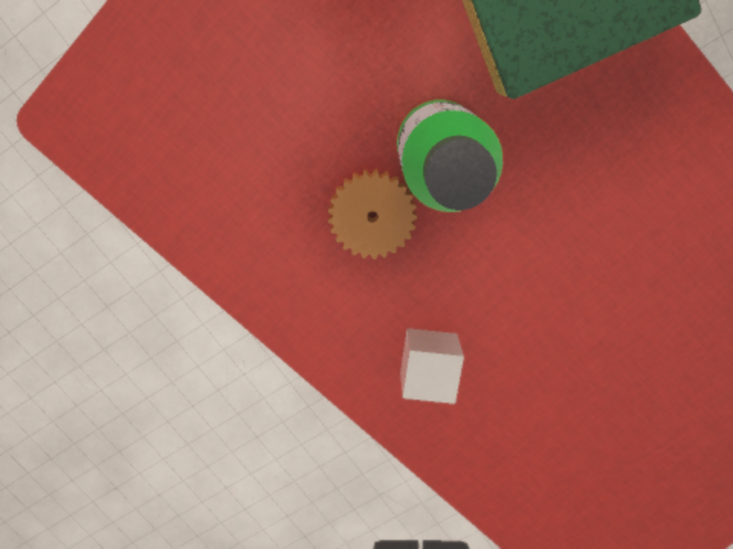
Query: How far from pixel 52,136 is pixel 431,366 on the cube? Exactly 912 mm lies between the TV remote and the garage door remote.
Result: 248 mm.
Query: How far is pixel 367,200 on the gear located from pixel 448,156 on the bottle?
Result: 98 mm.
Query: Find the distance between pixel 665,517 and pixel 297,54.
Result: 384 mm.
